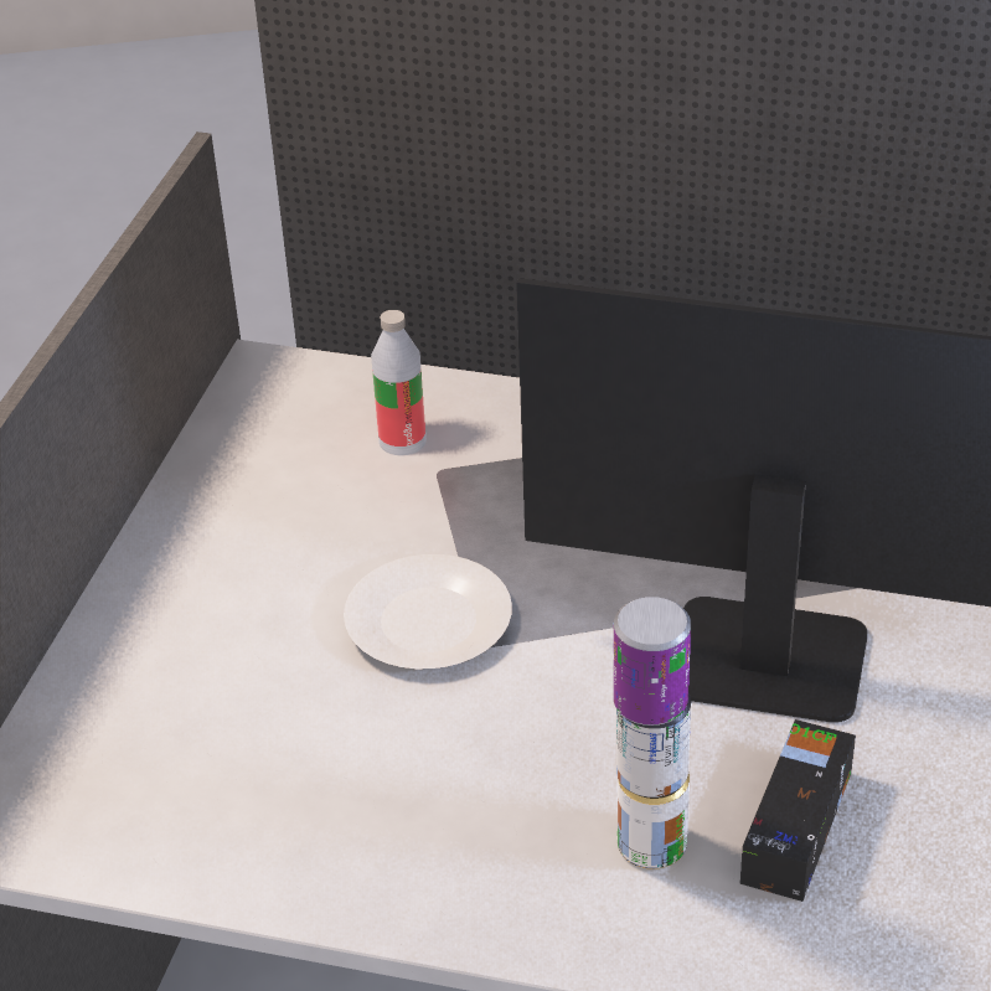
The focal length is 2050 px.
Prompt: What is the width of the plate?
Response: 0.6 ft

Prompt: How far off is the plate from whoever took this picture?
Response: 8 ft

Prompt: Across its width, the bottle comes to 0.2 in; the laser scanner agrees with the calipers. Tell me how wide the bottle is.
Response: It looks closer to 0.2 ft, so I'd double-check that 0.2 in.

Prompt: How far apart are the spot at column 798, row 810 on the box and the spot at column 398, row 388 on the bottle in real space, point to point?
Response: 2.7 ft

